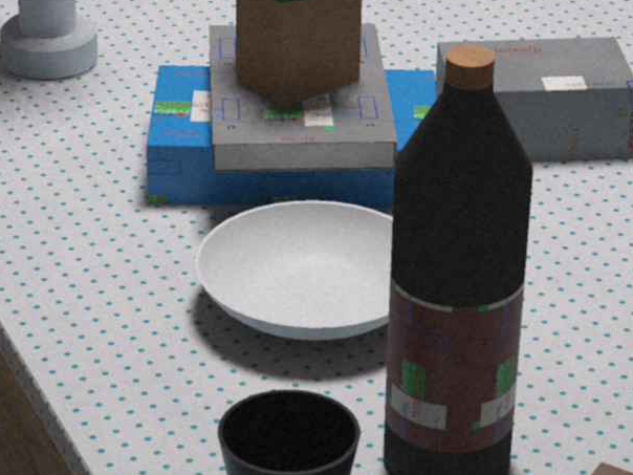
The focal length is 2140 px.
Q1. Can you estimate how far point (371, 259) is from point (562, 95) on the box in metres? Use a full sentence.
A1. As the crow flies, point (562, 95) on the box to point (371, 259) is 0.25 m.

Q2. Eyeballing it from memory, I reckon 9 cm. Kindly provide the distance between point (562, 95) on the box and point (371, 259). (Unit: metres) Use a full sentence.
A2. A straight line from point (562, 95) on the box to point (371, 259) would be 0.25 m long.

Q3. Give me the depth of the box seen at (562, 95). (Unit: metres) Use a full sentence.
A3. Relative to the camera, the box seen at (562, 95) sits at a depth of 1.8 m.

